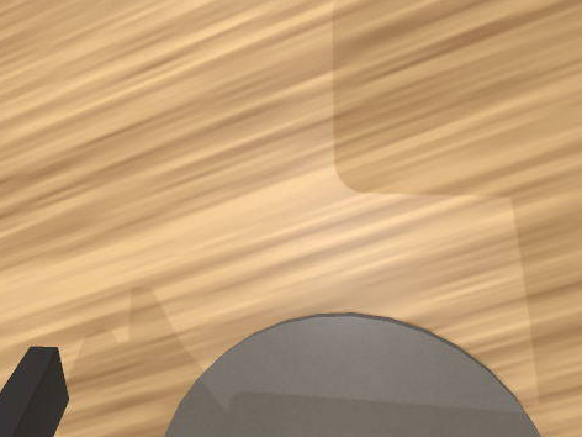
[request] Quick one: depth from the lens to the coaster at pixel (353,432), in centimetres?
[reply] 13.6 centimeters.
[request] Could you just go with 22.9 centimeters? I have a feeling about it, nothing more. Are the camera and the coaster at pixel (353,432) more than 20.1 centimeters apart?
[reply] No.
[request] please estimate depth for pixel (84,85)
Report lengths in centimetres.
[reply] 14.5 centimeters.
